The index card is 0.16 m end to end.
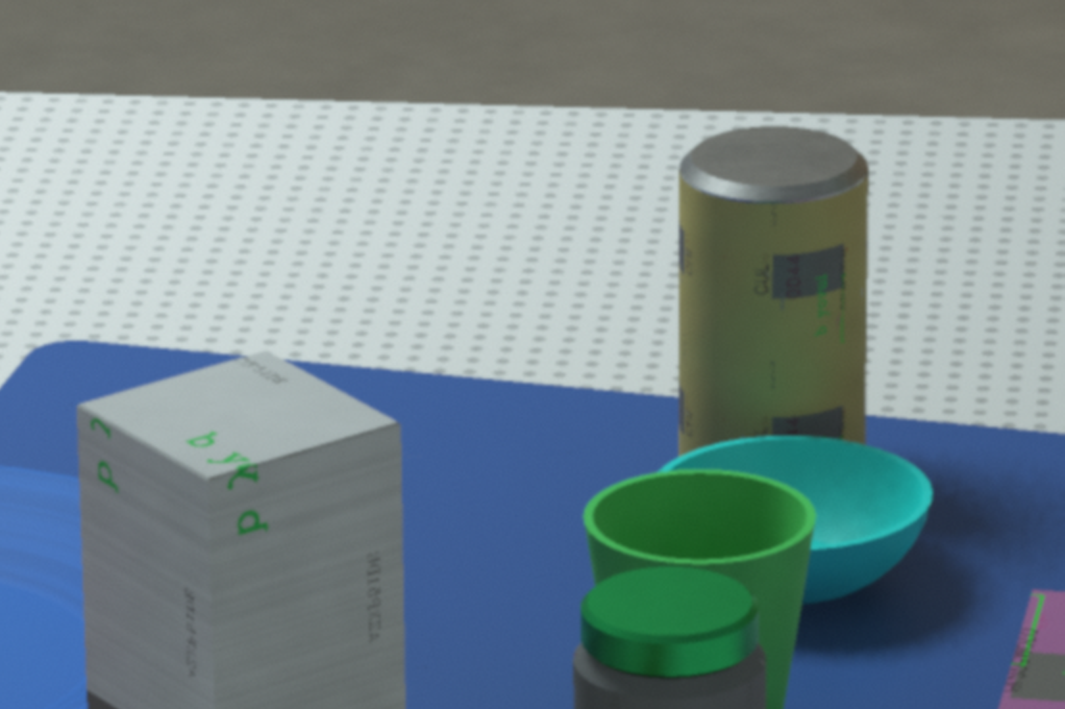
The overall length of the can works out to 0.11 m.
